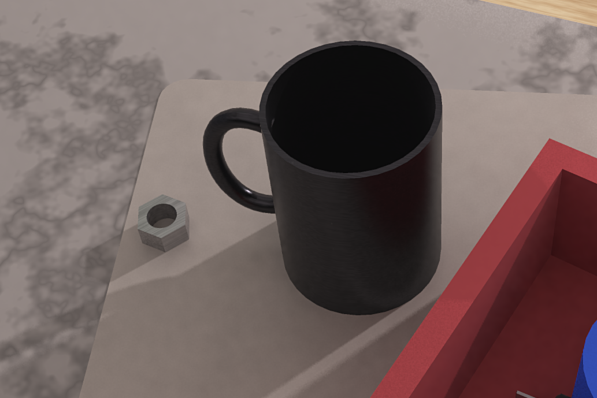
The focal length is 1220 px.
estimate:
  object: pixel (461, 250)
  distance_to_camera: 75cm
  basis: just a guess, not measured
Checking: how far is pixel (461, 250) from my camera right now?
64.6cm, roughly.
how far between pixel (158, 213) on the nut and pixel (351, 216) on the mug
Around 15cm.
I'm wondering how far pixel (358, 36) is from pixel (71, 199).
roughly 20.1cm
